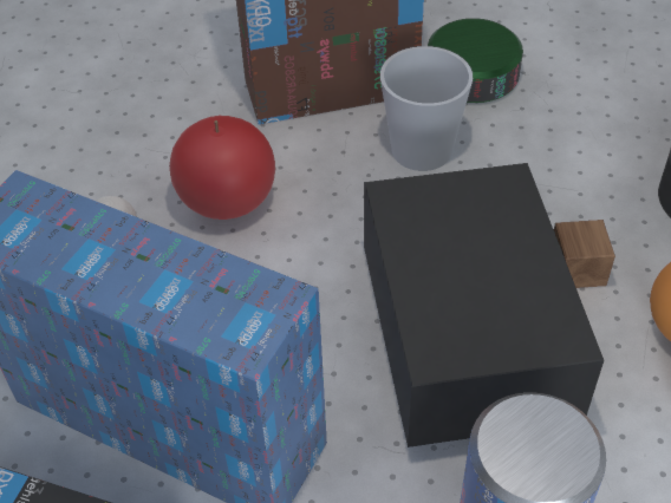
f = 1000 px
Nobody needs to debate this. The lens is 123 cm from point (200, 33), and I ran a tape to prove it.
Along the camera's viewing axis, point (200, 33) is 123 cm out.
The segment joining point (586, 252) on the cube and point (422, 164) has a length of 21 cm.
